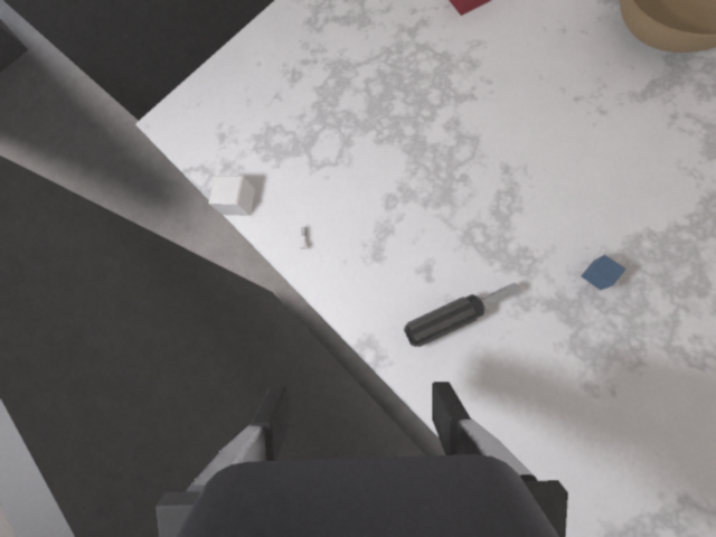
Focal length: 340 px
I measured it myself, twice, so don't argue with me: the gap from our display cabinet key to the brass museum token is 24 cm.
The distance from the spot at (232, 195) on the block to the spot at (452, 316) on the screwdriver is 23 cm.
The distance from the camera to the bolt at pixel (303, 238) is 33 cm.
